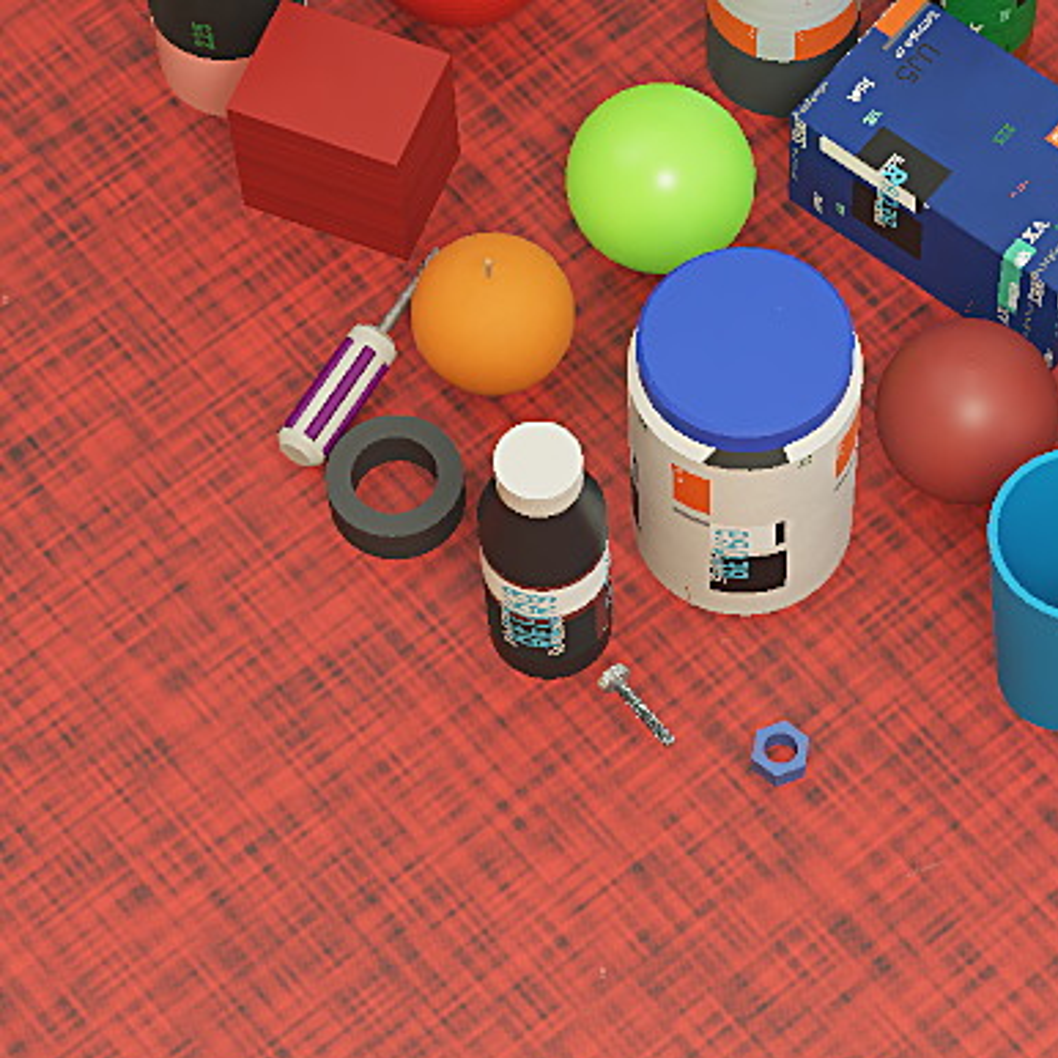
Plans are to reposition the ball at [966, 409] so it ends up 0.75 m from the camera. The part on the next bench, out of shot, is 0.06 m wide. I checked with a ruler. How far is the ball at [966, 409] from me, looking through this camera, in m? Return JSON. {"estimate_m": 1.5}
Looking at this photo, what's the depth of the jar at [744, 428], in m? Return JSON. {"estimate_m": 1.41}
